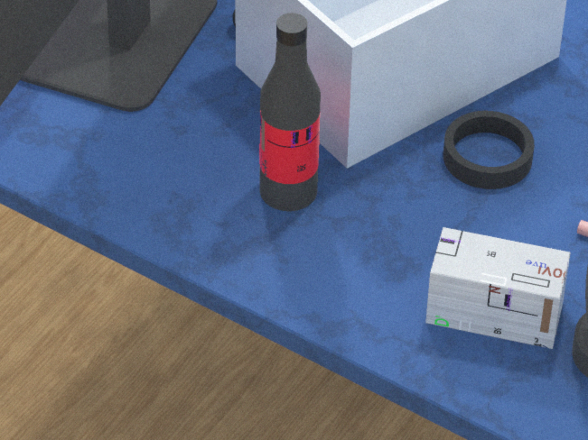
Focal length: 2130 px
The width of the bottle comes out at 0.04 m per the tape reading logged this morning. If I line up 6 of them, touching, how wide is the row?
Going by the figure you gave, it's 0.24 m.
